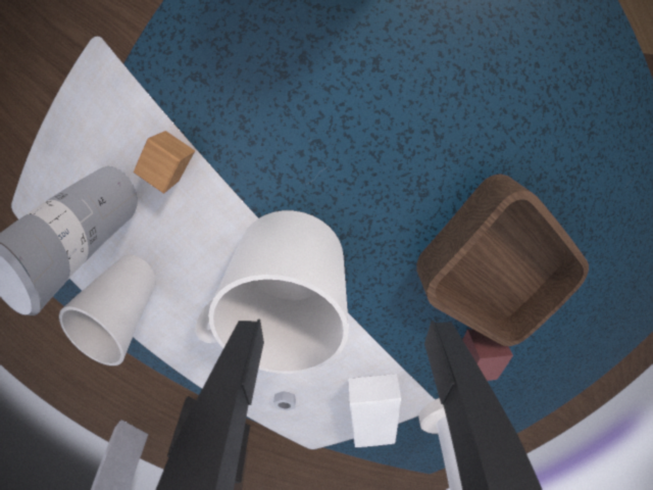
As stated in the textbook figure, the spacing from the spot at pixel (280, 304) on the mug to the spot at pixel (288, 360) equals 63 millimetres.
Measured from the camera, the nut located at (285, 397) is 353 millimetres away.
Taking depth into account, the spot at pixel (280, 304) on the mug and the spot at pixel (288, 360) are 63 millimetres apart.
